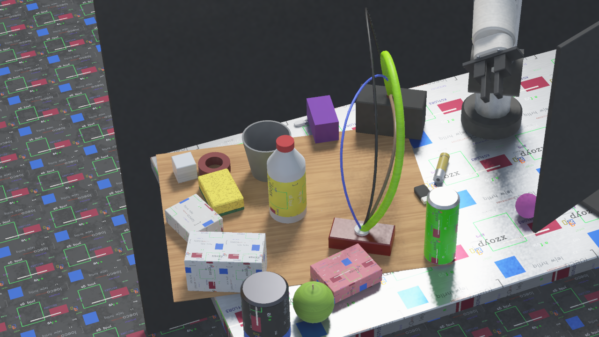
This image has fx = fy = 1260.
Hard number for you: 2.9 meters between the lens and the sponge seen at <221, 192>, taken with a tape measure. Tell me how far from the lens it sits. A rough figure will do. 2.9 meters
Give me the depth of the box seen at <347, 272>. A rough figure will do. About 2.7 meters
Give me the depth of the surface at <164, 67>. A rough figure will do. About 3.4 meters
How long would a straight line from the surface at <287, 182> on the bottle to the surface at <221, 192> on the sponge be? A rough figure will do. About 0.2 meters
